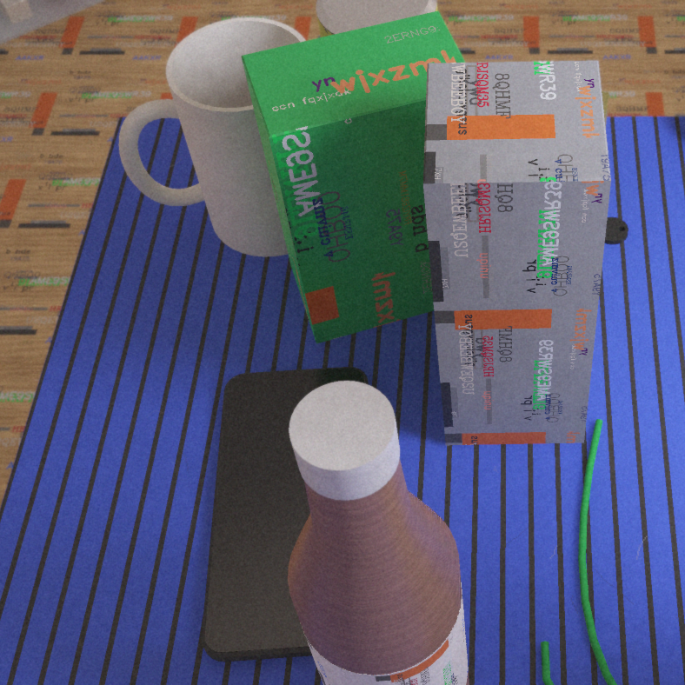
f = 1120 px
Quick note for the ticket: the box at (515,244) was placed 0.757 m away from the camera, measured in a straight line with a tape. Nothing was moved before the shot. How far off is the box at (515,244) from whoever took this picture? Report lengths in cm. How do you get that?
Distance from the camera ≈ 75.7 cm (your figure)
There's nothing to calculate: the depth is 75.7 cm.
